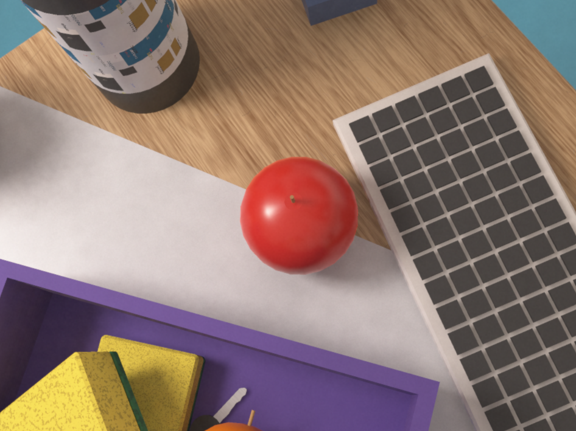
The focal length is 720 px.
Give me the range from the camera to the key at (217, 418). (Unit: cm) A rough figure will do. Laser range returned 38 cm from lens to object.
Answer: That's 38 cm.
